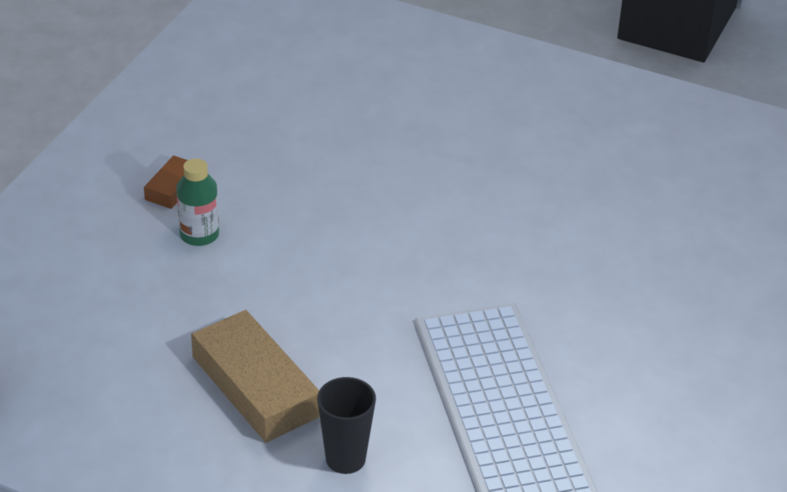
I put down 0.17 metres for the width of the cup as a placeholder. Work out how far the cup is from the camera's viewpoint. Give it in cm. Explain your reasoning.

Physical size ≈ 5.6 cm
Edges: (320, 421), (370, 429)
Size in pixels = sqrt((370 - 320)^2 + (429 - 421)^2) = 51 px
Focal length ≈ 1800 px
Depth = focal length * physical size / size in pixels = 1800 * 5.6 / 51 = 197.6 cm
